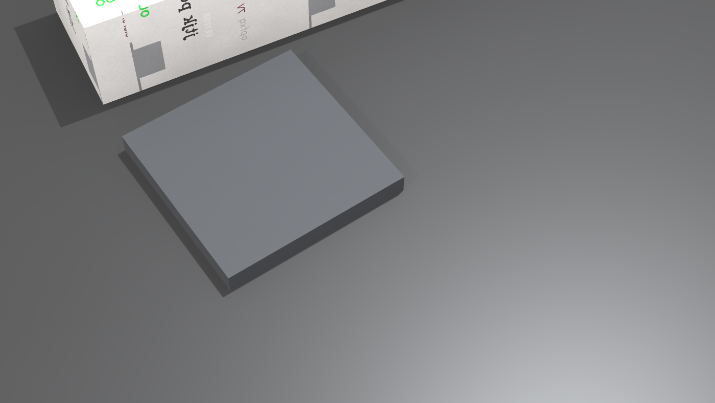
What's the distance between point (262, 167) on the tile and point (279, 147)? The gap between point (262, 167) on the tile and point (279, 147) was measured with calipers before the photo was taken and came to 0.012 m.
0.012 m
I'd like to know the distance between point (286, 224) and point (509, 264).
0.088 m
